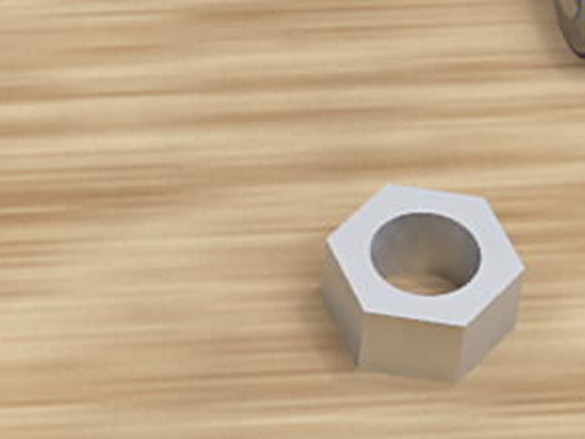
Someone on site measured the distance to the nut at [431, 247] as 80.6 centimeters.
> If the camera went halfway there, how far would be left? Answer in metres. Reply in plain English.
That comes to 0.403 m.
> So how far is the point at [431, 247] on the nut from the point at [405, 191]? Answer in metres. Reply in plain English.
The direct distance between the point at [431, 247] on the nut and the point at [405, 191] works out to 0.014 m.
